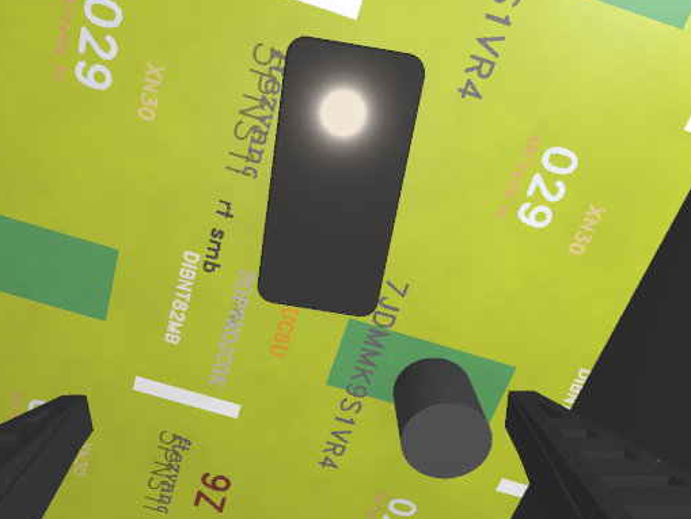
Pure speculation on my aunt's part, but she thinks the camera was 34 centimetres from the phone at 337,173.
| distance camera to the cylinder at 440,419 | 28.1 centimetres |
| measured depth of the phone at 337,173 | 27.2 centimetres |
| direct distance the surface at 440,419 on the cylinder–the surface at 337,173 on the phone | 15.4 centimetres |
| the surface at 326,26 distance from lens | 25.2 centimetres |
